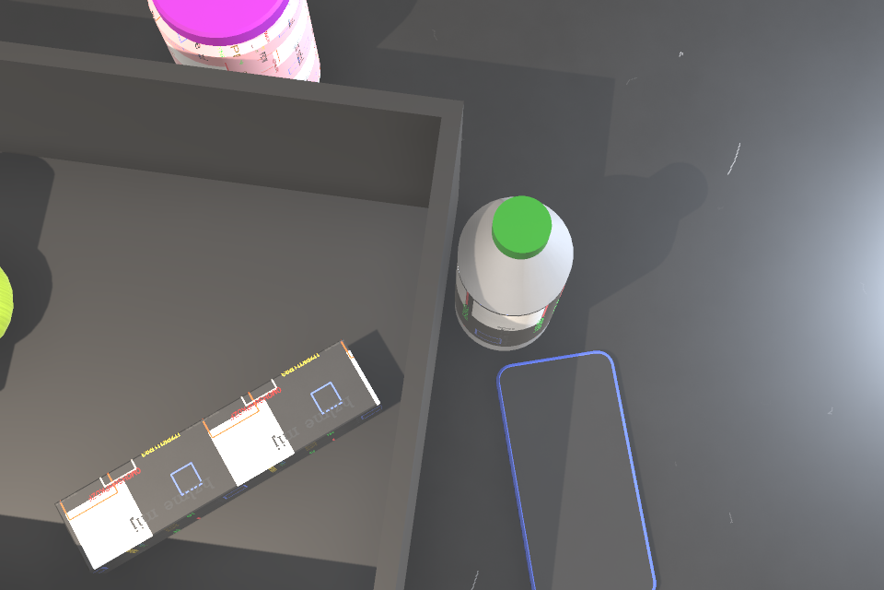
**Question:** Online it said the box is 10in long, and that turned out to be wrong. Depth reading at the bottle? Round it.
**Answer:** about 27in

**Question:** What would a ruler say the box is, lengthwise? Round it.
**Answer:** about 8in

